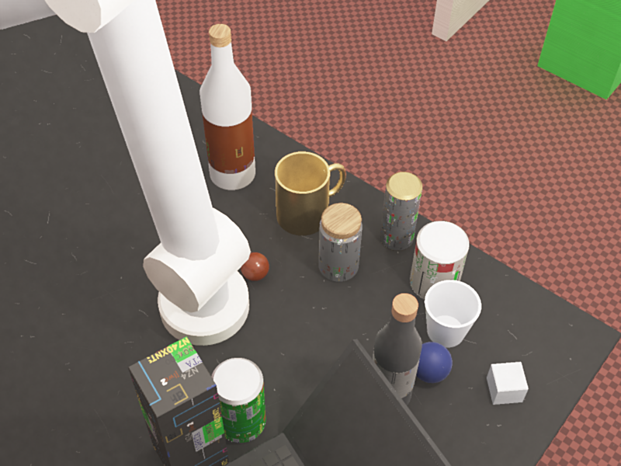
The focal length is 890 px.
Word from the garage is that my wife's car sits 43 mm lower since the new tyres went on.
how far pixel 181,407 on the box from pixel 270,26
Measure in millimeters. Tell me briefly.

Just about 2308 mm.

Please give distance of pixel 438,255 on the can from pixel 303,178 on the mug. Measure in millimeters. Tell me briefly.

Approximately 279 mm.

